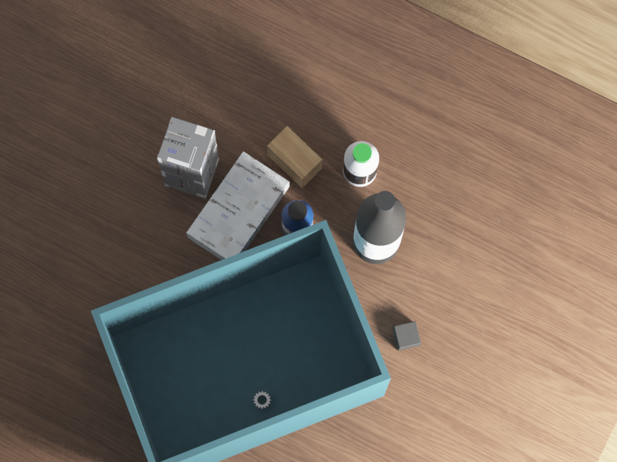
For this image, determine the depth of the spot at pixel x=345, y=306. 3.09 m
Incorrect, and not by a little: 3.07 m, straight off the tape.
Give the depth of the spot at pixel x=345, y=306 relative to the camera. 3.07 m
